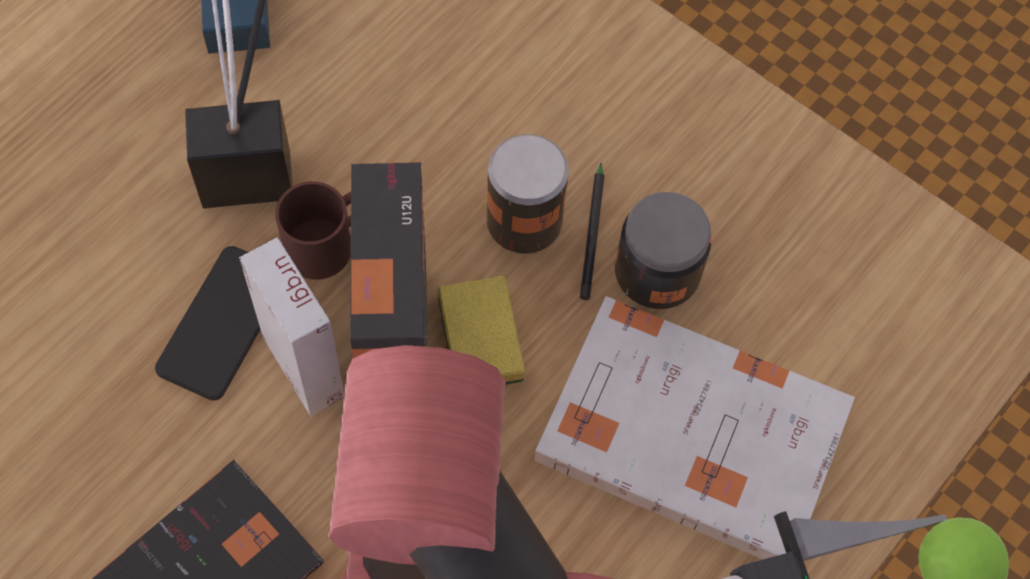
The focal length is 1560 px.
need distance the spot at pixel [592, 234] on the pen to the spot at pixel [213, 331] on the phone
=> 0.37 metres
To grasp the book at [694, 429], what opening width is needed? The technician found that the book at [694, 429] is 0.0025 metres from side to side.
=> That 0.0025 metres doesn't fit this picture. I'd estimate 0.17 metres.
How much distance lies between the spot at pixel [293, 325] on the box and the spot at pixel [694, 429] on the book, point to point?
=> 0.38 metres
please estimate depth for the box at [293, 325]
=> 1.28 metres
